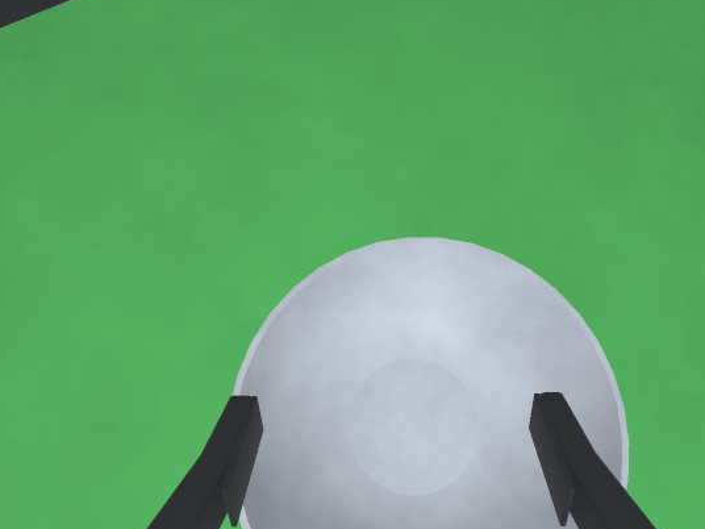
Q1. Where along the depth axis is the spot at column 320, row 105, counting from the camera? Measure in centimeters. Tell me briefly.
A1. 33 centimetres.

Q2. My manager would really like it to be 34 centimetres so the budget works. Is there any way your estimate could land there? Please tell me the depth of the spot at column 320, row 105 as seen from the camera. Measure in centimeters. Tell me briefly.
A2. 33 centimetres, roughly.

